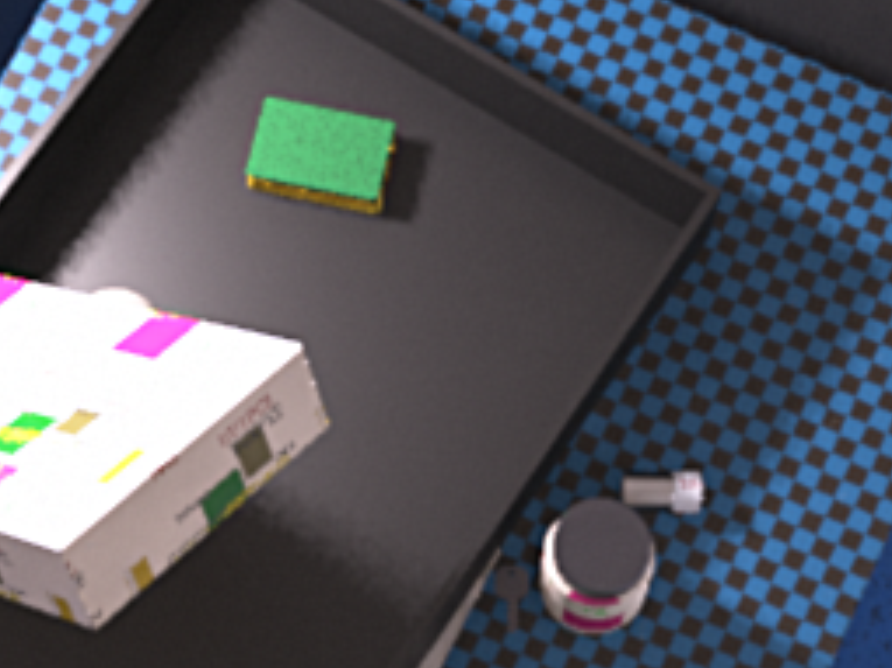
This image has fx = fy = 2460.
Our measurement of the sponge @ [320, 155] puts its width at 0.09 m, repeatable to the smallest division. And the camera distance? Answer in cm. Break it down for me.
Actual span ≈ 9.0 cm, as given
Endpoints: (256, 142), (387, 168)
Span in pixels = √((387 - 256)² + (168 - 142)²) = 134 px
Distance from the camera = focal length × actual span / span in pixels = 2460 × 9.0 / 134 = 165.2 cm
